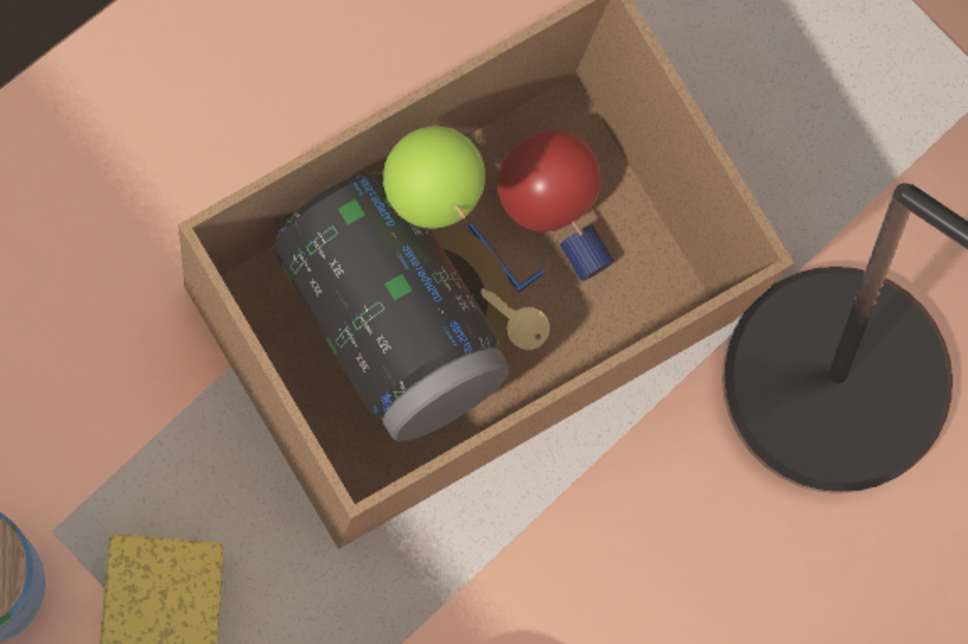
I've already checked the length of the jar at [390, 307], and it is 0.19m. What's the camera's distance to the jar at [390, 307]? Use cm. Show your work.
Actual size ≈ 19.0 cm, as given
Edges: (321, 192), (458, 415)
Size in pixels = √((458 − 321)² + (415 − 192)²) = 262 px
Focal length ≈ 2370 px
Distance = focal length × actual size ÷ size in pixels = 2370 × 19.0 ÷ 262 = 171.9 cm
